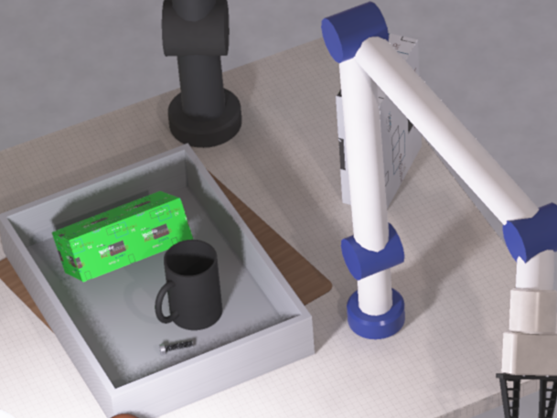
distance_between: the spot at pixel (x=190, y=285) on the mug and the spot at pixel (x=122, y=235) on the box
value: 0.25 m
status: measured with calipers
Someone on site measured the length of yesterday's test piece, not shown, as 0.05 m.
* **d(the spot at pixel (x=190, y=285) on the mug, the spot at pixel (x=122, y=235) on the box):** 0.25 m
